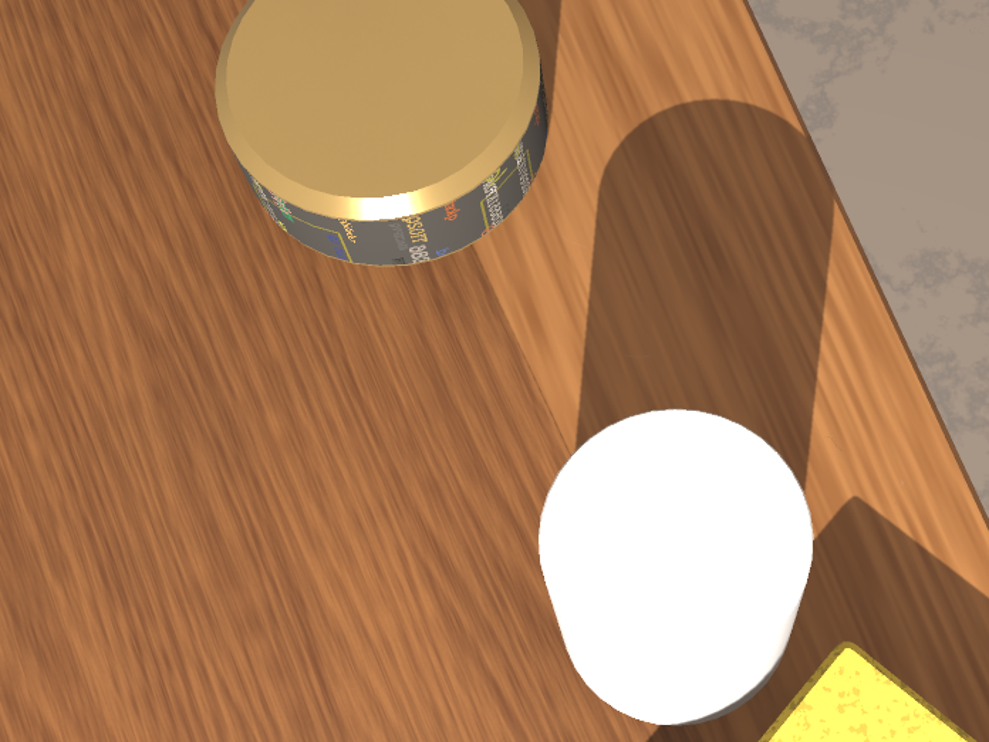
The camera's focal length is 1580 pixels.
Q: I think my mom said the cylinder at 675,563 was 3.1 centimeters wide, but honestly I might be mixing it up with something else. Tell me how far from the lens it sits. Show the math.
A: Actual size: about 5.7 cm
Endpoints: (553, 604), (810, 524)
Size in pixels = sqrt((810 - 553)^2 + (604 - 524)^2) = 269 px
Depth = focal length * actual size / size in pixels = 1580 * 5.7 / 269 = 33.5 cm
